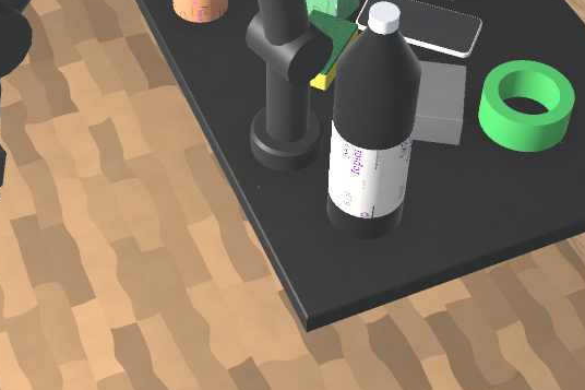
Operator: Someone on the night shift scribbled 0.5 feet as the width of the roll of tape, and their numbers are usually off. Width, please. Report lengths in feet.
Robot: Around 0.4 feet
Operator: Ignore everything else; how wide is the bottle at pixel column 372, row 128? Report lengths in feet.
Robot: Around 0.3 feet
